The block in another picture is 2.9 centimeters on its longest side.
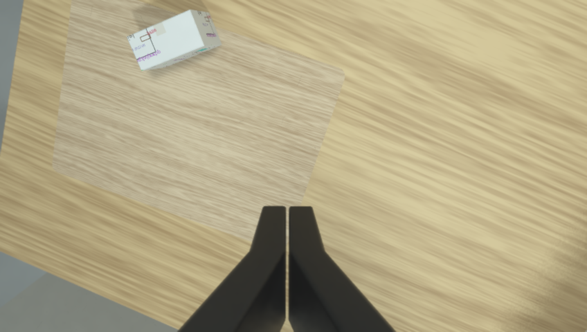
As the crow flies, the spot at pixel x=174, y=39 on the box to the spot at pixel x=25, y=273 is 178.9 centimeters.
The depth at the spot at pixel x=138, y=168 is 47.4 centimeters.
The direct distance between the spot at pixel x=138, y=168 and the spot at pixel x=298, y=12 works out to 24.8 centimeters.
